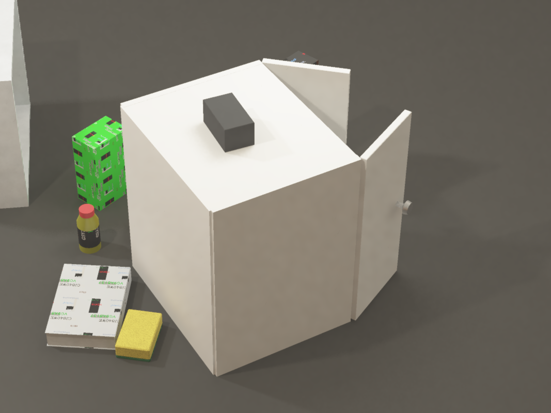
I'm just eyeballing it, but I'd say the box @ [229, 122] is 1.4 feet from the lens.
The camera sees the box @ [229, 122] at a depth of 7.5 feet.
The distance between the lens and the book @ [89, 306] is 8.3 feet.
